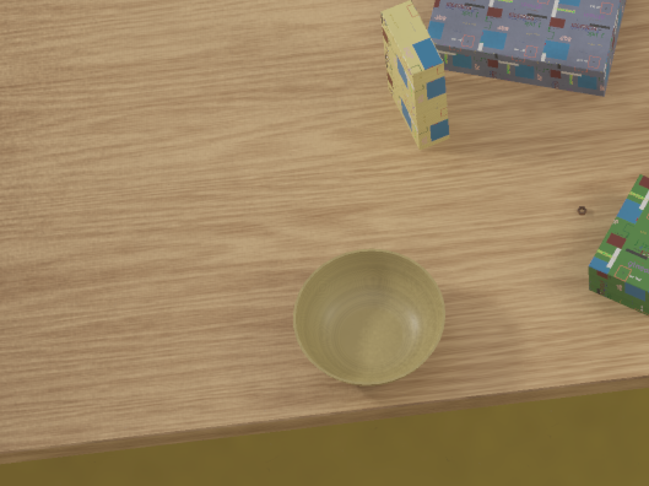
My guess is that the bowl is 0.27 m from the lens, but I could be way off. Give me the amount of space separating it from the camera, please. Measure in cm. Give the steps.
Real span ≈ 17.1 cm
Edge pixels: (293, 317), (444, 317)
Span in the image = 444 − 293 = 151 px
Focal length ≈ 3700 px
Depth = focal length × real span ÷ span in the image = 3700 × 17.1 ÷ 151 = 419.0 cm
